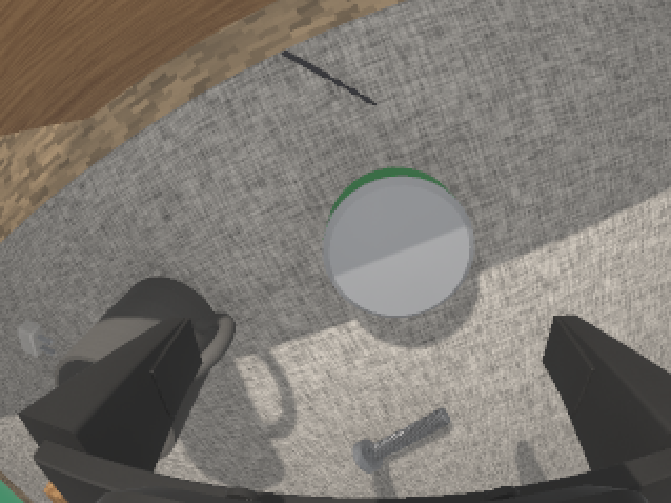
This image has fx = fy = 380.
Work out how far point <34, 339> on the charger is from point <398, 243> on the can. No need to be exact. About 13 inches apart.
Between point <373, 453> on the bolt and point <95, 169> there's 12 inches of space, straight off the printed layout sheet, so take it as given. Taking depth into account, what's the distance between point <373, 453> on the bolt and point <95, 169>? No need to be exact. Straight line: 12 inches.
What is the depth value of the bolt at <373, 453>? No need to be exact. Depth: 11 inches.
